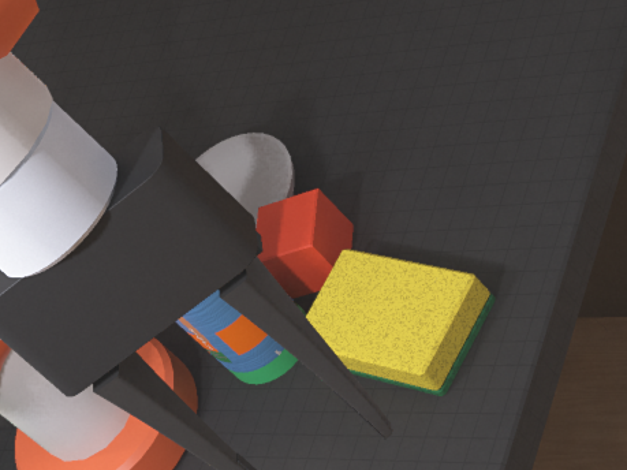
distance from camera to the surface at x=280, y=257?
148 cm.

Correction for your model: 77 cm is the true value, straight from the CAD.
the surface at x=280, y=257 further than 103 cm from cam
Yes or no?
No.

